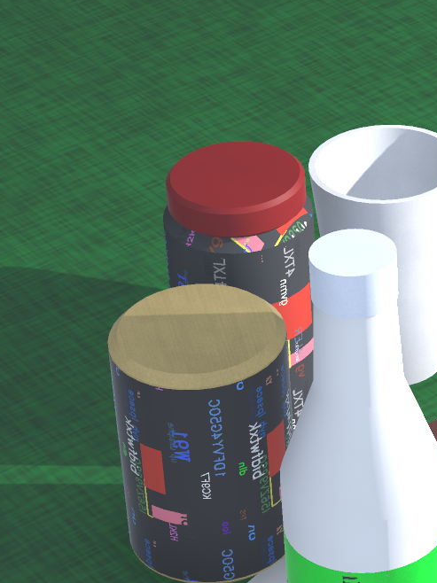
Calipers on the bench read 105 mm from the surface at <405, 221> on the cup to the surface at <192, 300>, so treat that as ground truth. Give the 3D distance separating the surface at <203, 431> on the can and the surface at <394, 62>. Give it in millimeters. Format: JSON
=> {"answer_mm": 417}
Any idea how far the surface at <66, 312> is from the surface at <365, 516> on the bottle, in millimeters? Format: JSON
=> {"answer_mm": 350}
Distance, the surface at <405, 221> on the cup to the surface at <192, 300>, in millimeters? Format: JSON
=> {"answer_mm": 105}
